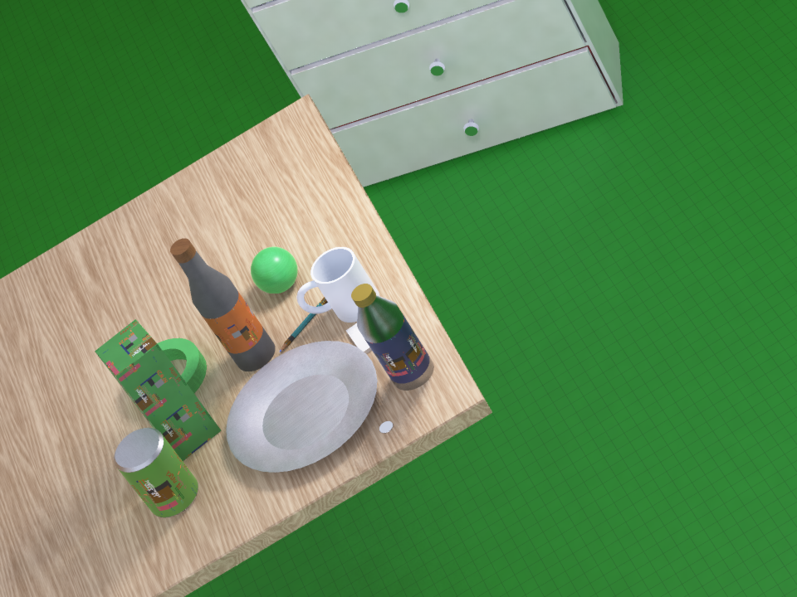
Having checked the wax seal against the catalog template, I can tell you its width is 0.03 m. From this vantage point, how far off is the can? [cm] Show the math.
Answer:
Physical size ≈ 7.3 cm
Endpoints: (133, 489), (178, 456)
Apparent size = √((178 - 133)² + (489 - 456)²) = 56 px
Focal length ≈ 2630 px
Distance from the camera = focal length × physical size / apparent size = 2630 × 7.3 / 56 = 342.8 cm
